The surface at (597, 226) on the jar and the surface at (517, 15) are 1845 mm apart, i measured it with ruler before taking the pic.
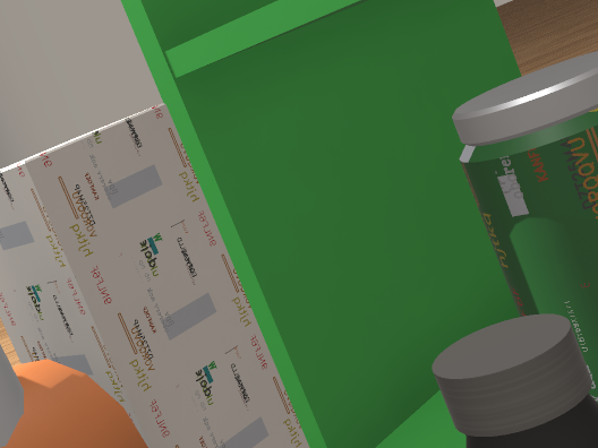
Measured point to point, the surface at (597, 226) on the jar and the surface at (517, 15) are 1845 mm apart.
